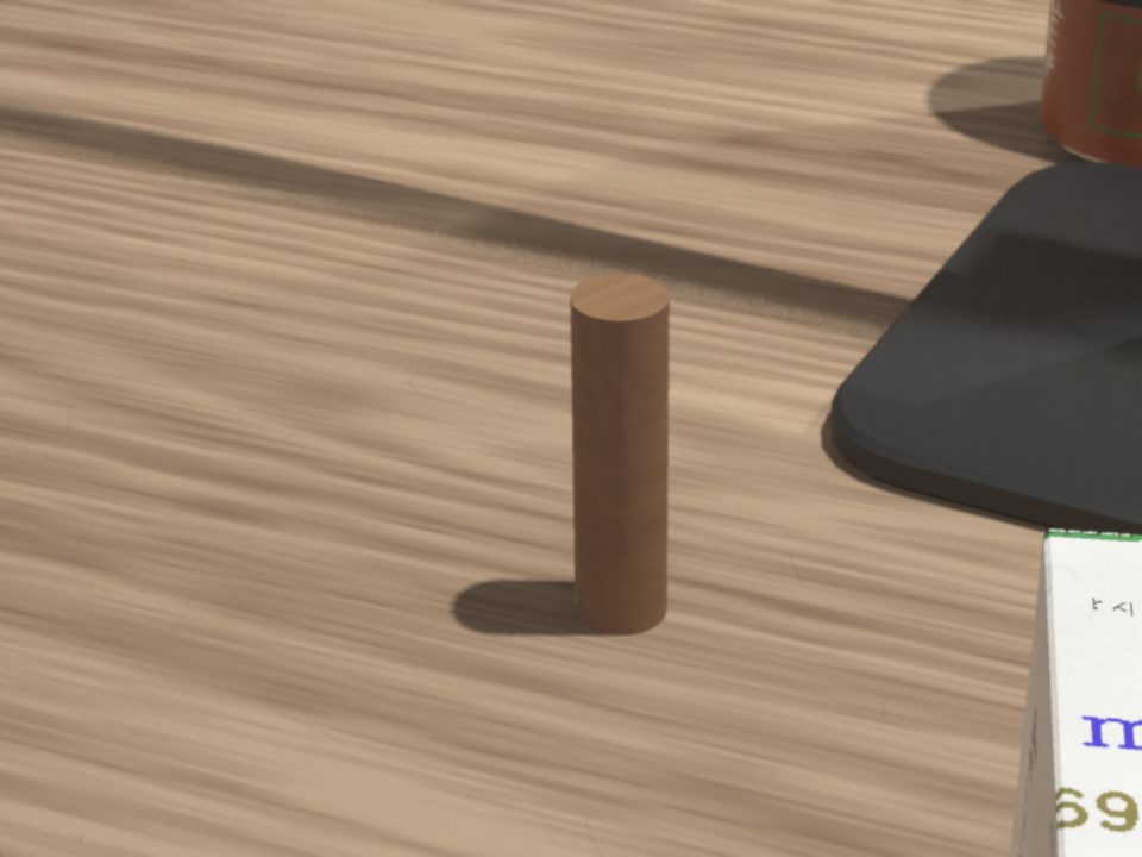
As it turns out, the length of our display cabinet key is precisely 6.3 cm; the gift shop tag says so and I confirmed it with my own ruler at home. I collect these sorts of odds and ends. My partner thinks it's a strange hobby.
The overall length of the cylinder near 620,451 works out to 7.6 cm.
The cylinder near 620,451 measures 1.9 cm across.
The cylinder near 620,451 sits 47.6 cm from the camera.
